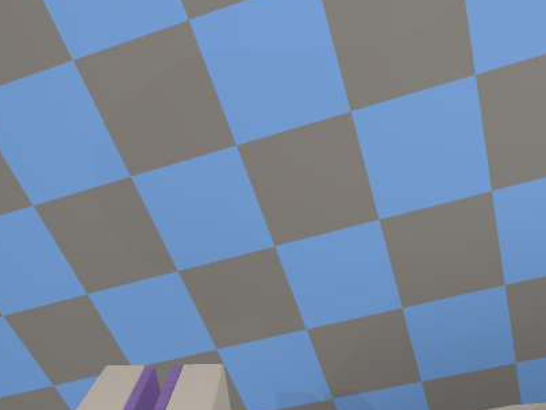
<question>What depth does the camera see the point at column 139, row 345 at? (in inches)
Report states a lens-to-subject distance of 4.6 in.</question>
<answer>4.6 in</answer>
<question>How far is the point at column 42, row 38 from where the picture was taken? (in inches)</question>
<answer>3.6 in</answer>
